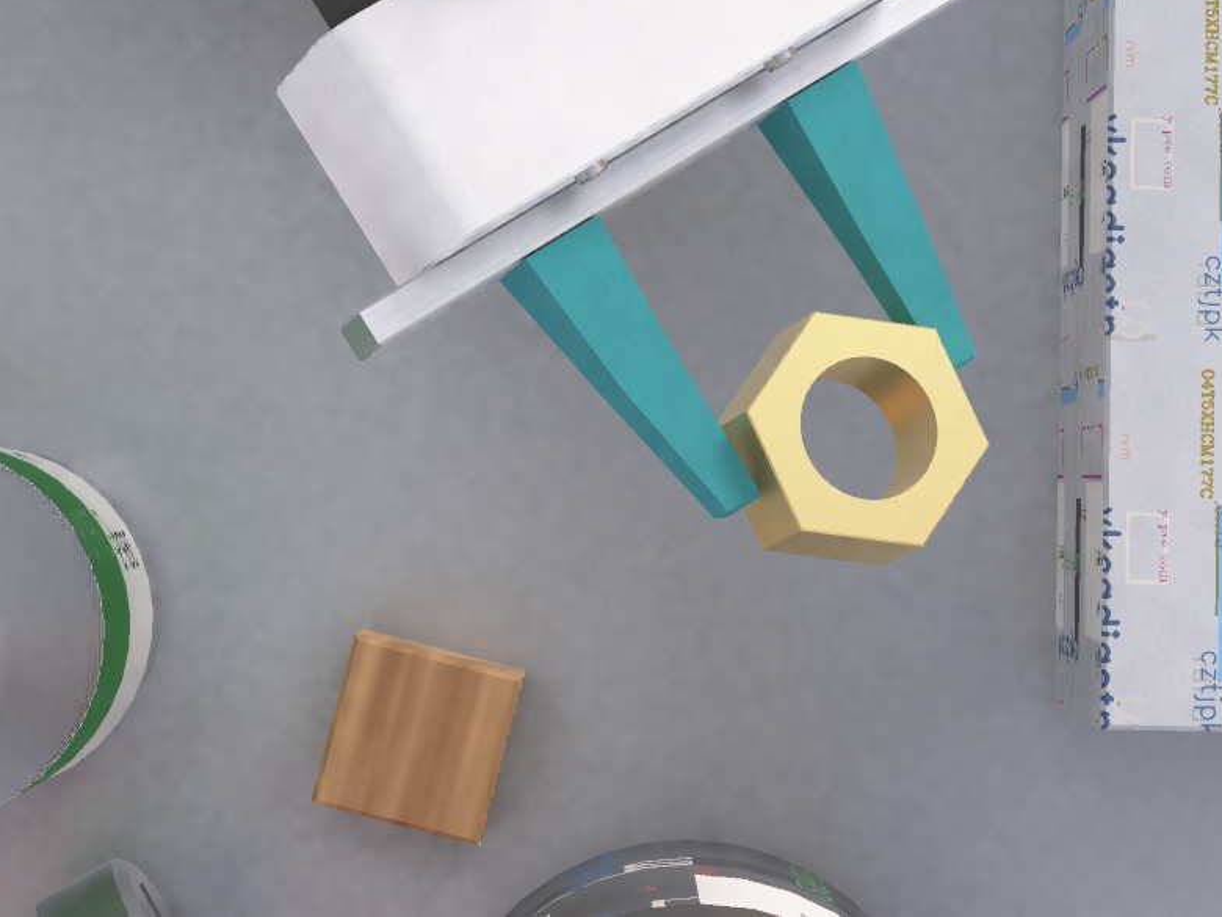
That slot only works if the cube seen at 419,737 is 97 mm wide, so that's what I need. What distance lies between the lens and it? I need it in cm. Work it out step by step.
Physical size ≈ 2.9 cm
Endpoints: (333, 714), (501, 758)
Size in the image = sqrt((501 - 333)^2 + (758 - 714)^2) = 174 px
Focal length ≈ 4550 px
Depth = focal length * physical size / size in the image = 4550 * 2.9 / 174 = 75.8 cm
